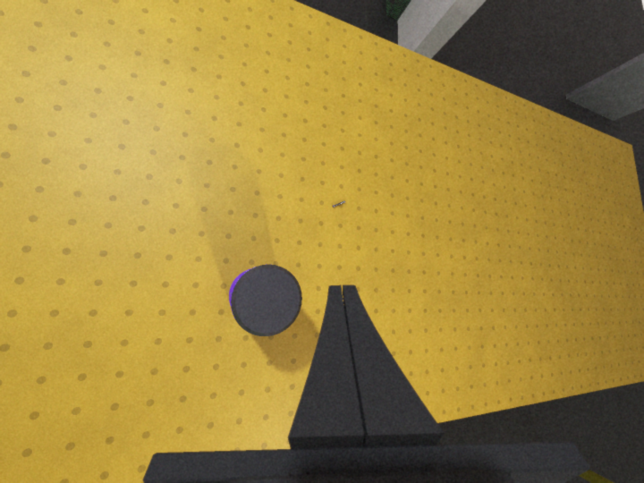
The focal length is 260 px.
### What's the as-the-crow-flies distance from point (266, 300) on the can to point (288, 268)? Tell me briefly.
roughly 13 centimetres

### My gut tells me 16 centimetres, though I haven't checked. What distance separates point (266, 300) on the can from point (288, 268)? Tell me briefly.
Roughly 13 centimetres.

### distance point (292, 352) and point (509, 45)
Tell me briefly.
~277 centimetres

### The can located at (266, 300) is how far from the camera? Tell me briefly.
26 centimetres or so.

